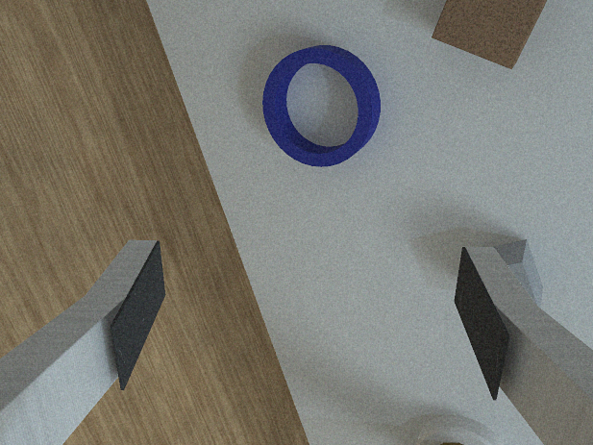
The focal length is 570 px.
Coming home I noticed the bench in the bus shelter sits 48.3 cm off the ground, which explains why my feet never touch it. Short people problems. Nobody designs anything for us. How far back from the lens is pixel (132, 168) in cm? 82.4 cm from the camera.
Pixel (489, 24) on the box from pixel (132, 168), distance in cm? Close to 57.6 cm.
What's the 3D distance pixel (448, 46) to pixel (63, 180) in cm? 50.6 cm or so.
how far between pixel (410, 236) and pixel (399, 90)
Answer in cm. Around 13 cm, point to point.
